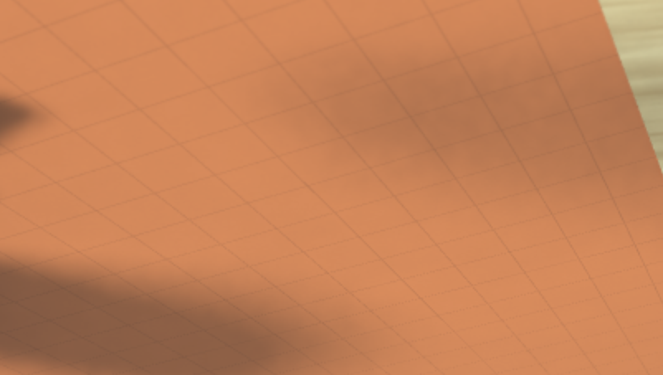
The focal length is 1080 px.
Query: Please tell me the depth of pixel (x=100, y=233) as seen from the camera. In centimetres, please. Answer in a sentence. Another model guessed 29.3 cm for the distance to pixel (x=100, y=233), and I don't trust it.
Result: Relative to the camera, pixel (x=100, y=233) sits at a depth of 21.8 cm.
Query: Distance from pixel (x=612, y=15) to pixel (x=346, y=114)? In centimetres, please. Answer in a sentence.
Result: As the crow flies, pixel (x=346, y=114) to pixel (x=612, y=15) is 4.8 cm.
